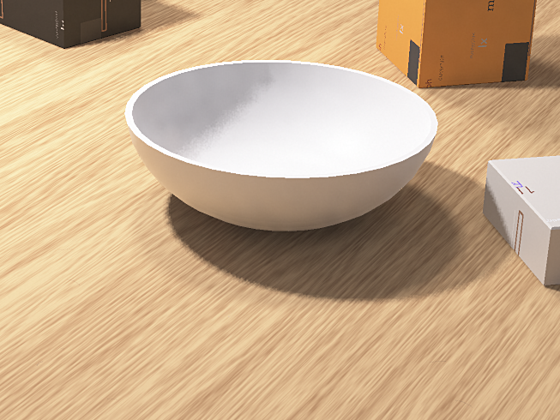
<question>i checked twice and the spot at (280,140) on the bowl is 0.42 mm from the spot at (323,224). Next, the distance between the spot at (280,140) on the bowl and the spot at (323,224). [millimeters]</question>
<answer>Roughly 97 mm. The 0.42 mm figure must have the wrong number or unit.</answer>
